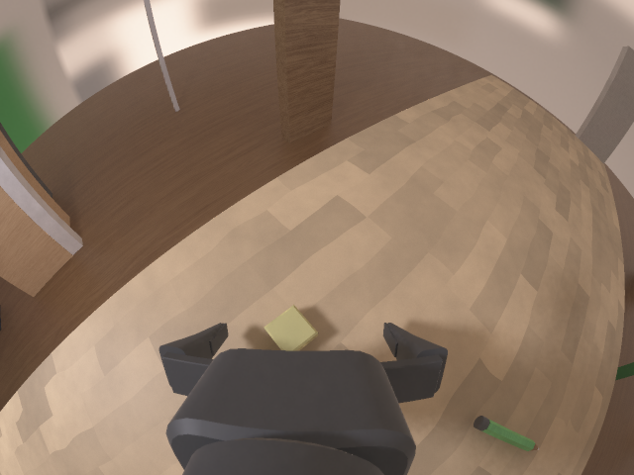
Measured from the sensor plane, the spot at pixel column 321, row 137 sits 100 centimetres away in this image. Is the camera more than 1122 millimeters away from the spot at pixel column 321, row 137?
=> no
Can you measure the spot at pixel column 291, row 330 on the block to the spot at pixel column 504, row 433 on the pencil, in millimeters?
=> 145 millimeters
